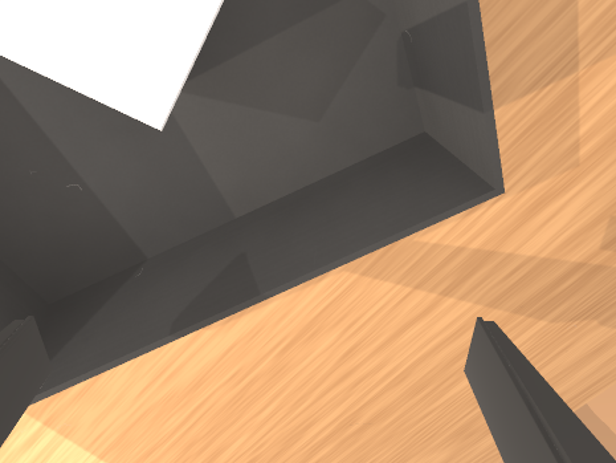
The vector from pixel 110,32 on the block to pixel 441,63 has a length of 8.4 cm.
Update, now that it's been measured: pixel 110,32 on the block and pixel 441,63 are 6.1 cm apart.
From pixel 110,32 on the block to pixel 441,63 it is 6.1 cm.
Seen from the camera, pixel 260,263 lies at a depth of 9.9 cm.
